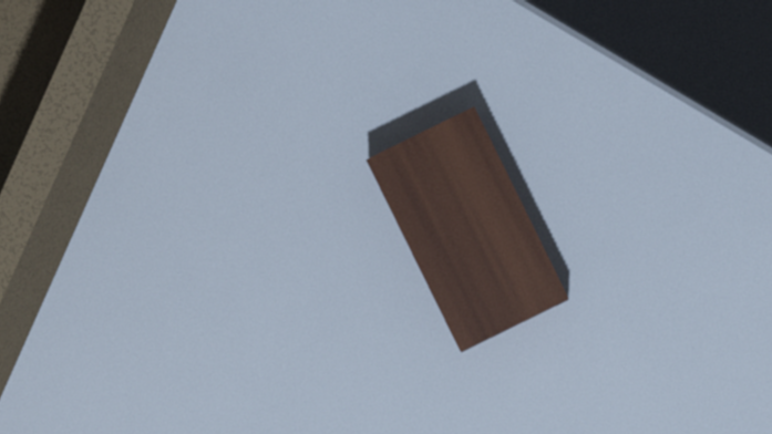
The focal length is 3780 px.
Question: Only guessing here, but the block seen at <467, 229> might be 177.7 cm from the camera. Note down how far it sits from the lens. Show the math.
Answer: Actual size ≈ 3.4 cm
Edge pixels: (413, 256), (521, 203)
Size in the image = sqrt((521 - 413)^2 + (256 - 203)^2) = 120 px
Distance from the camera = focal length * actual size / size in the image = 3780 * 3.4 / 120 = 107.1 cm
